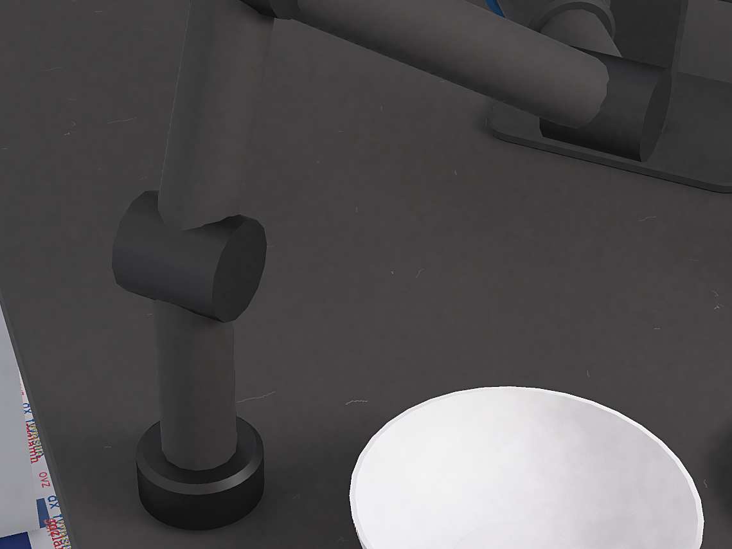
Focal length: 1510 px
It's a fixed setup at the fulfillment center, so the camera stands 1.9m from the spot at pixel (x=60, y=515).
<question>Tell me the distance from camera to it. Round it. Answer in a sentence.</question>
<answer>It's 1.9m away.</answer>
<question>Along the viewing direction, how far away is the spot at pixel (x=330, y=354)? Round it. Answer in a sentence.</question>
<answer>That's 0.87m.</answer>
